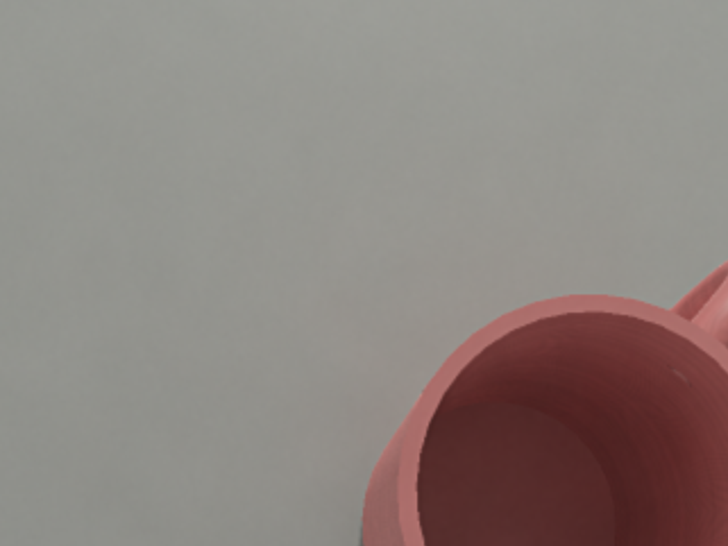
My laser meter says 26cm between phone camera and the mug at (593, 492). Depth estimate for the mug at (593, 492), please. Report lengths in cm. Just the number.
26

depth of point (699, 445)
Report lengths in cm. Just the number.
19.9

